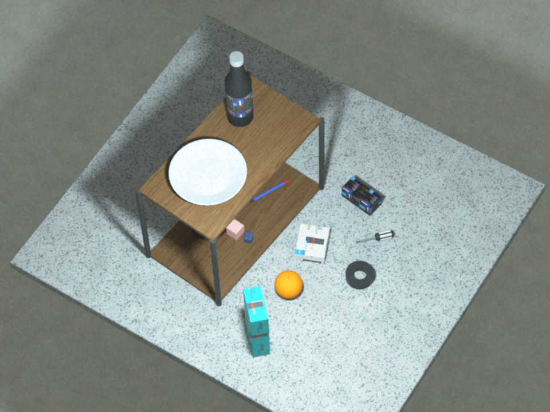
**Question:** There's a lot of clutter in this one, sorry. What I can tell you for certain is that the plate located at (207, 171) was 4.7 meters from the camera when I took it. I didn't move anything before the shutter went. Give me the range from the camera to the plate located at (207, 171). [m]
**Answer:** 4.7 meters

